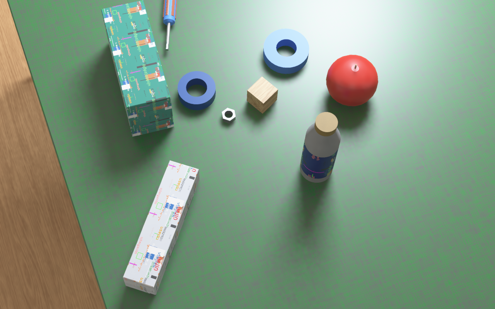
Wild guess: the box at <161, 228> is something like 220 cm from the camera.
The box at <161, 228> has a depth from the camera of 121.2 cm.
